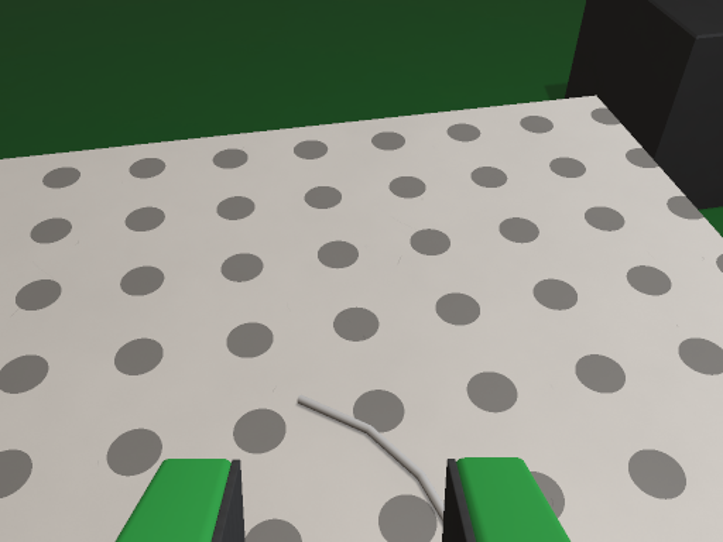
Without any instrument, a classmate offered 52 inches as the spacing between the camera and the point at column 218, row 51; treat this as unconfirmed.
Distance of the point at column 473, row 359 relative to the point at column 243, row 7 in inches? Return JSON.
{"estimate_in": 88.1}
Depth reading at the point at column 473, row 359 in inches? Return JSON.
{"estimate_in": 11.8}
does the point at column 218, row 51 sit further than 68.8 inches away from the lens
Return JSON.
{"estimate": true}
